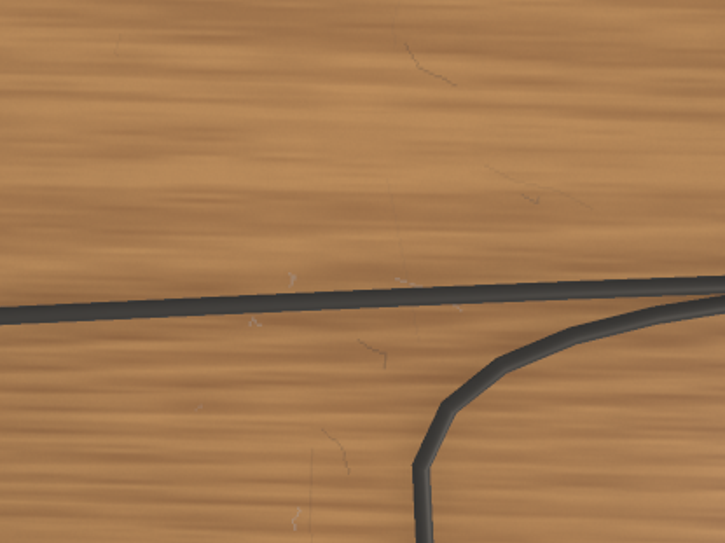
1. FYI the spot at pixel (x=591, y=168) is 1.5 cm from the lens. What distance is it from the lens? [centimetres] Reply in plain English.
1.5 cm can't be right. It looks like about 23.8 cm.
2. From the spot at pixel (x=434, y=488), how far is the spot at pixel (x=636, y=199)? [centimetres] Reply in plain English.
Close to 9.1 cm.
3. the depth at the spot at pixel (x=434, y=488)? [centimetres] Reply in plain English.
Estimated at 24.3 cm.
